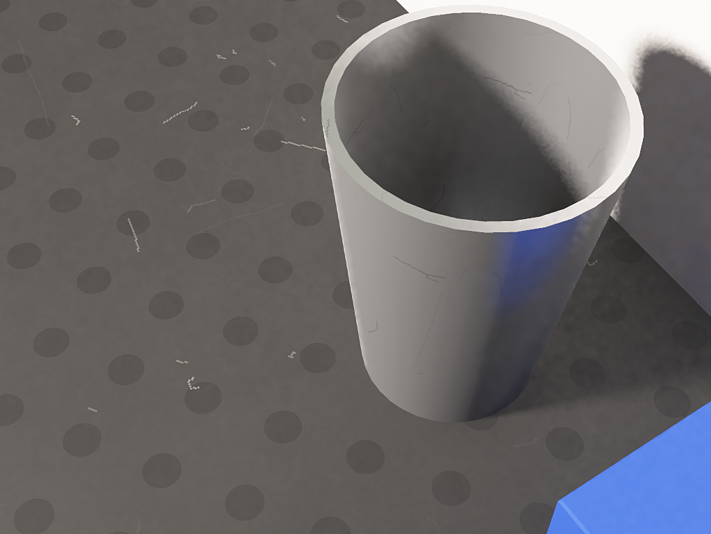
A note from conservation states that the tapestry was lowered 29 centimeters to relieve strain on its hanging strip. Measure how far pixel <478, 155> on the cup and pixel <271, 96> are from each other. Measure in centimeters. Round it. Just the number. 11
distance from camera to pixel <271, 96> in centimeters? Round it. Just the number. 40
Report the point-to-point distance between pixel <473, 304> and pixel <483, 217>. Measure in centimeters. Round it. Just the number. 7
